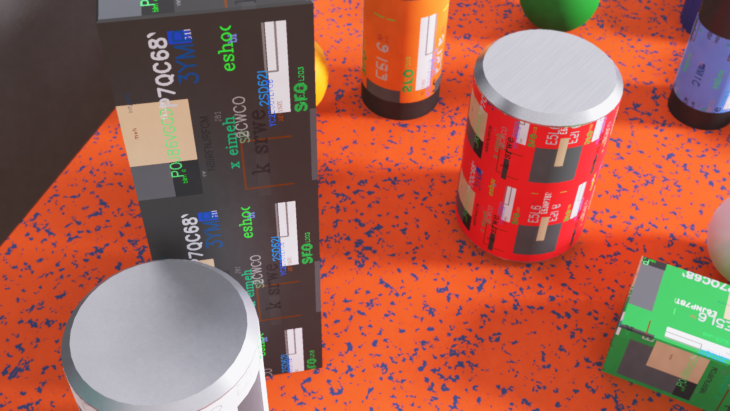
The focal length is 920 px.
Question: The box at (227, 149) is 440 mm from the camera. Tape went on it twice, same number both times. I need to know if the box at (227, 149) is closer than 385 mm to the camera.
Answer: no

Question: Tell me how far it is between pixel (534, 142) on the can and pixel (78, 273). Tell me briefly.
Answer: Straight line: 328 mm.

